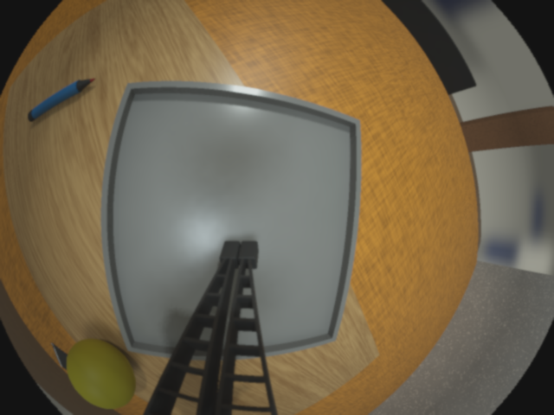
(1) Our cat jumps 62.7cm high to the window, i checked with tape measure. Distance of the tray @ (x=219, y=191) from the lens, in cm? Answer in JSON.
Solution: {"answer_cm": 11.7}
